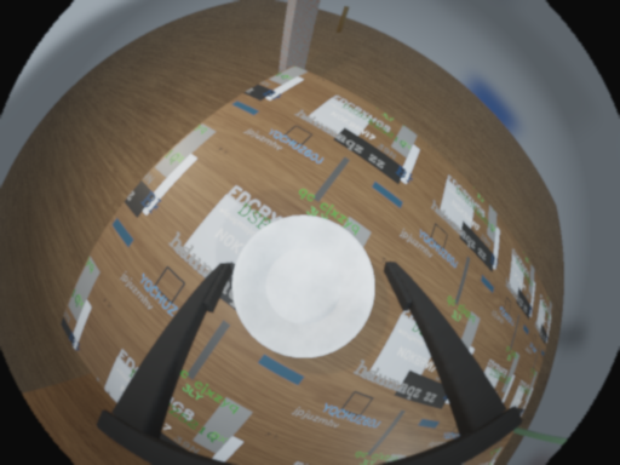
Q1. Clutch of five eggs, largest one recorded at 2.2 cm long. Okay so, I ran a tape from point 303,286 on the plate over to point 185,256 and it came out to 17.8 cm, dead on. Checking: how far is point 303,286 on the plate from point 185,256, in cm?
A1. Based on your figure, 17.8 cm.

